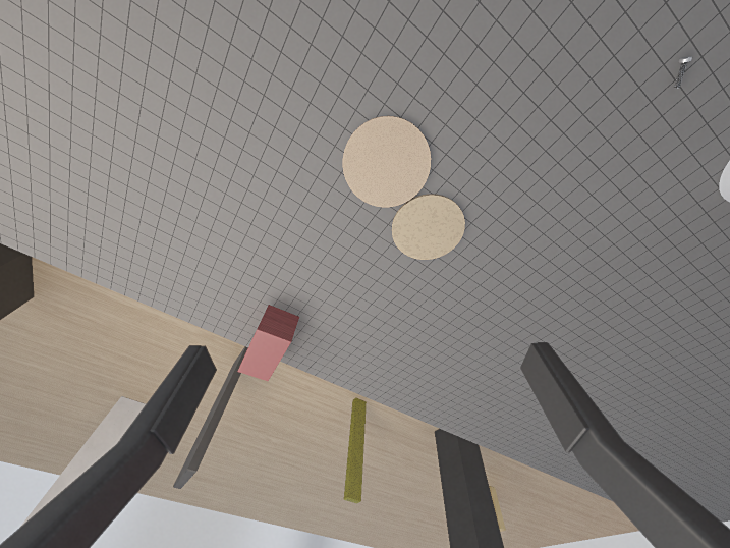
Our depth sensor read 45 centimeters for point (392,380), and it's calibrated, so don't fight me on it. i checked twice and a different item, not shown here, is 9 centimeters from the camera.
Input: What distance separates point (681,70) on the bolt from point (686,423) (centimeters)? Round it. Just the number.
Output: 57
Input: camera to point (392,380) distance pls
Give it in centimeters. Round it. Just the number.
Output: 45
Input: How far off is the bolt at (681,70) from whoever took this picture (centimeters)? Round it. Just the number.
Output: 20
